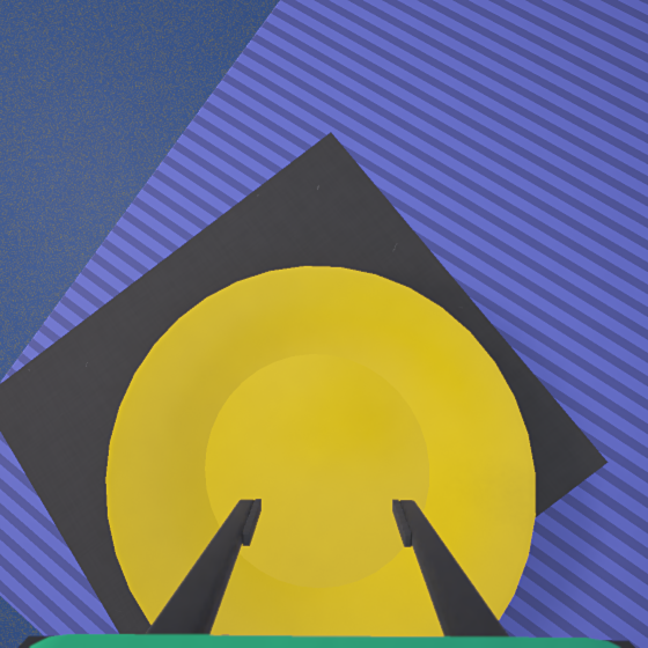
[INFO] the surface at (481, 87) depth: 8.3 in.
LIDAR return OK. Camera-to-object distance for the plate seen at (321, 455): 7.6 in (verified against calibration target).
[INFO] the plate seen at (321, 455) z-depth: 7.6 in.
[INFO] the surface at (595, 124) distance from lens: 8 in.
